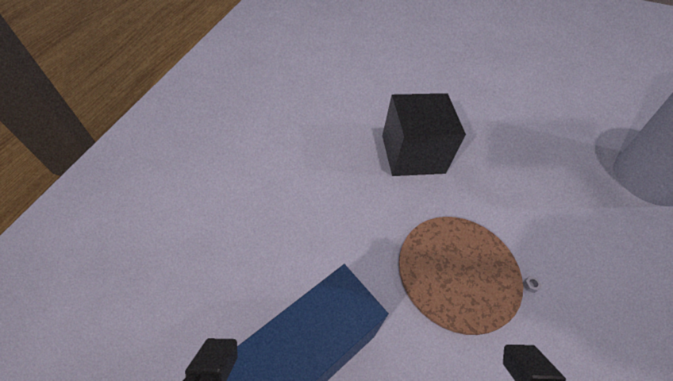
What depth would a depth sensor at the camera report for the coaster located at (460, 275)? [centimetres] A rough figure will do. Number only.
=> 25
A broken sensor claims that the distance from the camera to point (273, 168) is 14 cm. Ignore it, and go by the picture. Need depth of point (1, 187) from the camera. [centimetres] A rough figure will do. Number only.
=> 136
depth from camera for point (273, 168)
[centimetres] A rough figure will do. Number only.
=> 30
